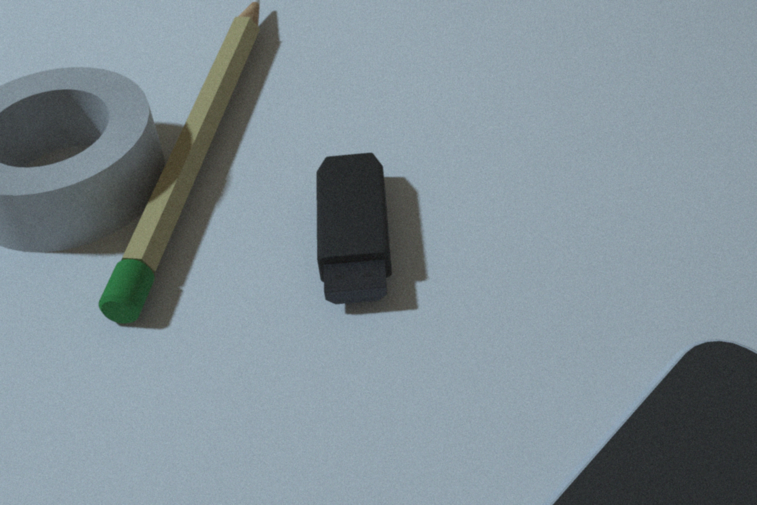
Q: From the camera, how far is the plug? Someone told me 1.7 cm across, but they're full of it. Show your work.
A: Actual size ≈ 1.7 cm
Endpoints: (317, 231), (388, 225)
Size in pixels = √((388 - 317)² + (231 - 225)²) = 71 px
Focal length ≈ 1050 px
Depth = focal length × actual size / size in pixels = 1050 × 1.7 / 71 = 25.1 cm
